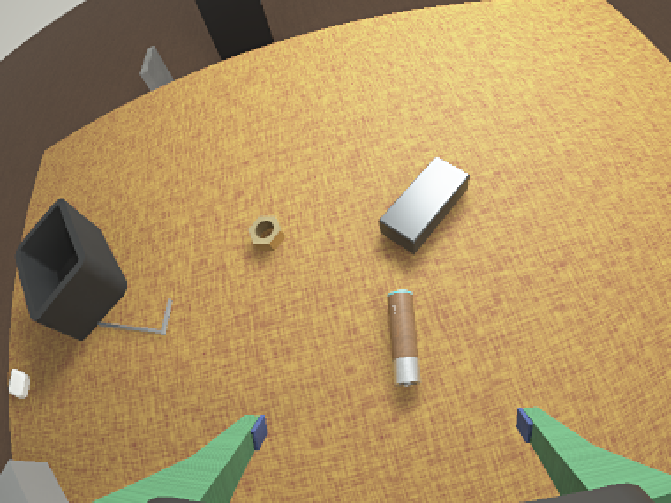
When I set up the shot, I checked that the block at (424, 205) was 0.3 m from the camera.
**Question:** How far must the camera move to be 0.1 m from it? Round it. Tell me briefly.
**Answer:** That would be 0.2 m.

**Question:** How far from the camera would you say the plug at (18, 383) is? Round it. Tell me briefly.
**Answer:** The camera depth at the plug at (18, 383) is 0.32 m.

